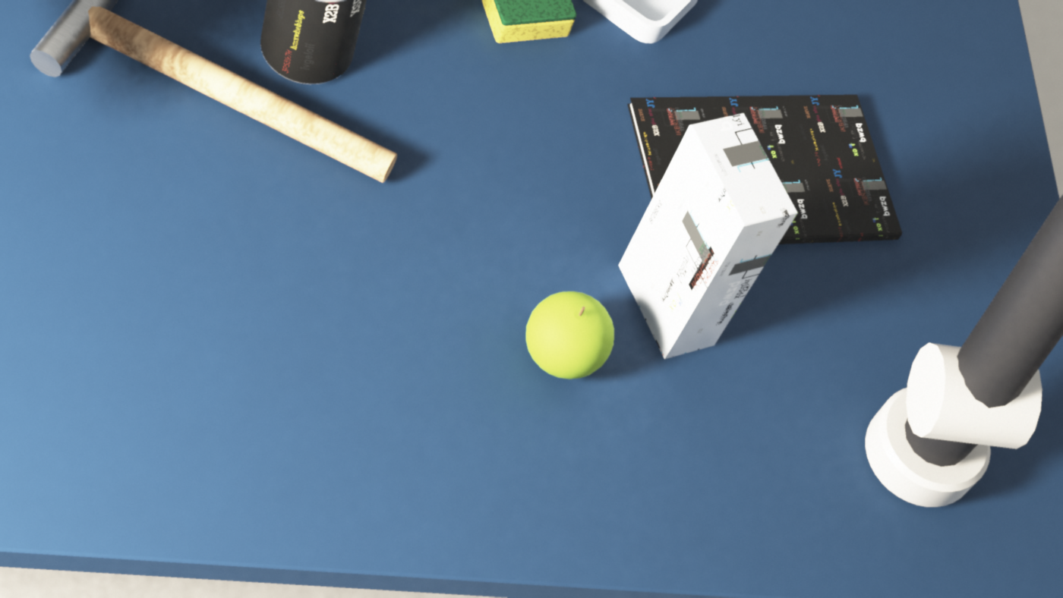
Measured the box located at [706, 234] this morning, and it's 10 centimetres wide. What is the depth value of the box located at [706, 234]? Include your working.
Real size = 10.0 cm (given)
Opposite edges: (651, 202), (760, 271)
Apparent size = √((760 - 651)² + (271 - 202)²) = 129 px
Focal length ≈ 1890 px
Distance from the camera = focal length × real size / apparent size = 1890 × 10.0 / 129 = 146.5 cm
